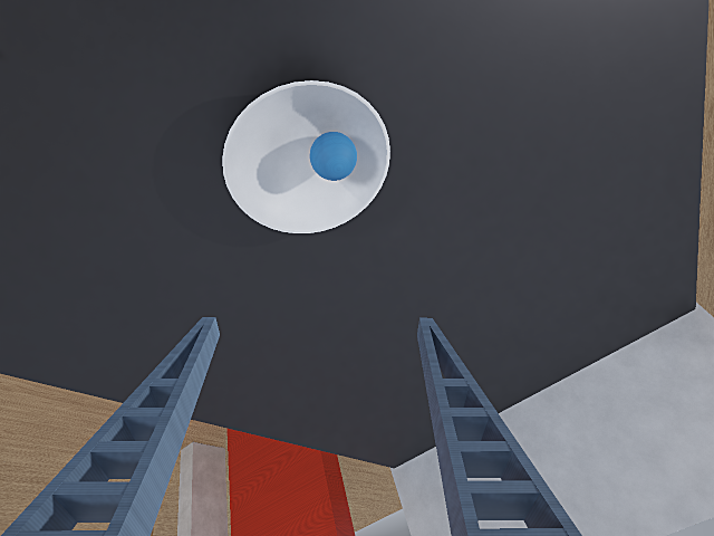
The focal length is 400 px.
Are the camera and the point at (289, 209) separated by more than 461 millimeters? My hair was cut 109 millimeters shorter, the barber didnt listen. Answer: no
